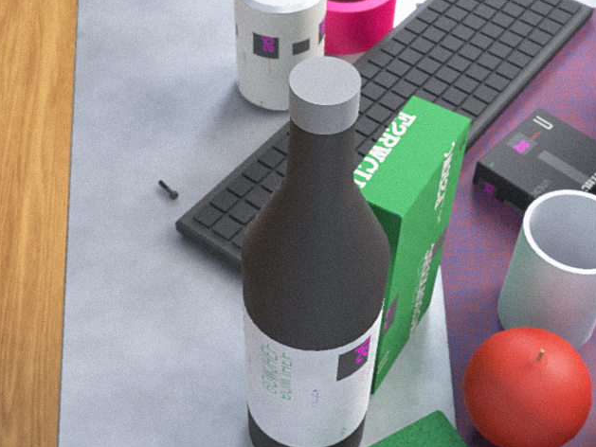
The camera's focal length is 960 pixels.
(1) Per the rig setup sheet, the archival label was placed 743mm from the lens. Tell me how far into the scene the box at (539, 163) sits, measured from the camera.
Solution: Roughly 749mm
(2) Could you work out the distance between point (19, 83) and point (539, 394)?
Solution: Roughly 1438mm
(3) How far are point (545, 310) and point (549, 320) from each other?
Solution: Roughly 11mm
